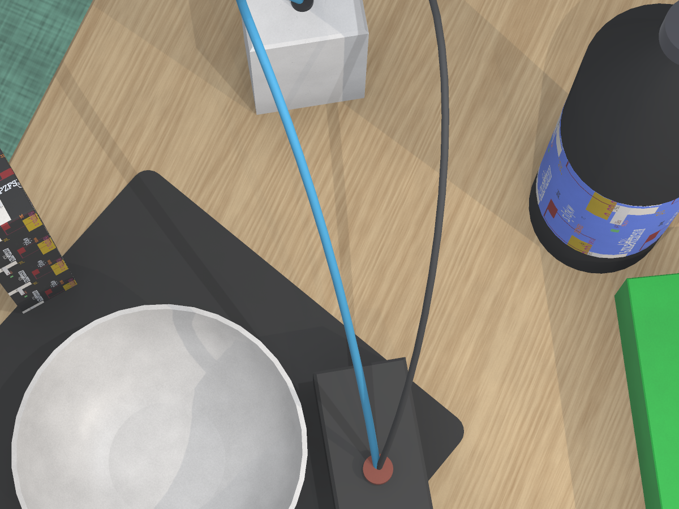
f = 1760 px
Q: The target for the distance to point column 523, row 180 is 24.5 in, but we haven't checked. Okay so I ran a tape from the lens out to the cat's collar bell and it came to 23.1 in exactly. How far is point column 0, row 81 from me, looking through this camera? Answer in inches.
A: 71.8 in
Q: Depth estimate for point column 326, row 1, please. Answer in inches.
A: 40.9 in
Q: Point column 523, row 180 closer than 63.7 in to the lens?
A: yes
